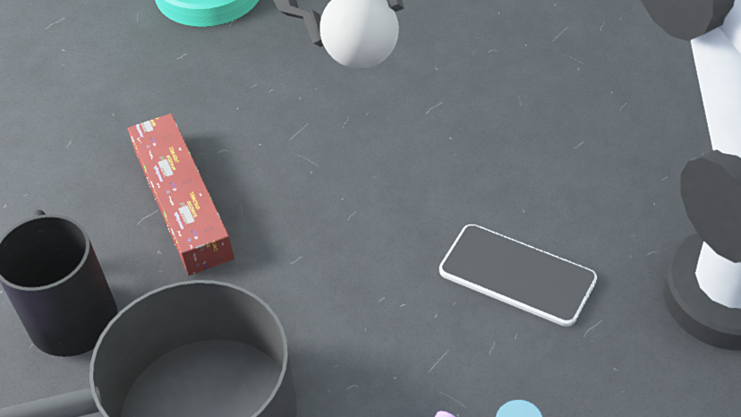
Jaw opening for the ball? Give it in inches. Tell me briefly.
Roughly 2.5 inches.
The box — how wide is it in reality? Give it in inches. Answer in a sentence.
I'd put it at 2 inches.
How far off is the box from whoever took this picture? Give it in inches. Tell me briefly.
47 inches from the camera.
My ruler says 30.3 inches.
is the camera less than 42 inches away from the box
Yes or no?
yes
